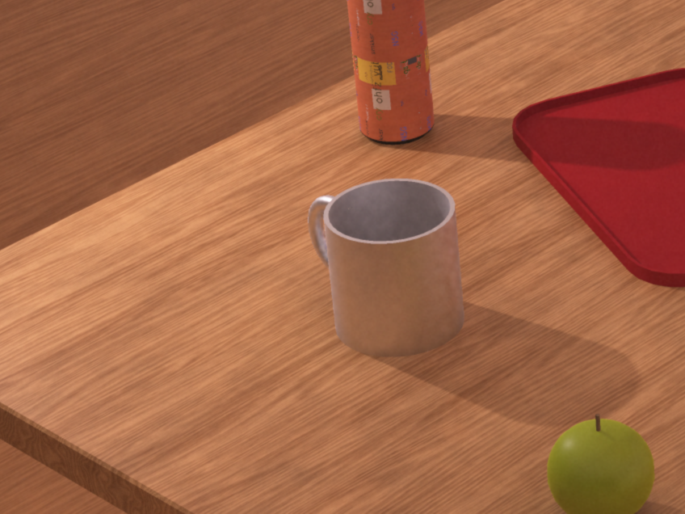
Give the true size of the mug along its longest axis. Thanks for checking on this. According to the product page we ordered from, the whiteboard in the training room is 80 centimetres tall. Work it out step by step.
Depth ≈ 187.1 cm
Opposite edges: (378, 180), (393, 356)
Apparent size = sqrt((393 - 378)^2 + (356 - 180)^2) = 177 px
Focal length ≈ 2990 px
True size = depth * apparent size / focal length = 187.1 * 177 / 2990 = 11.1 cm
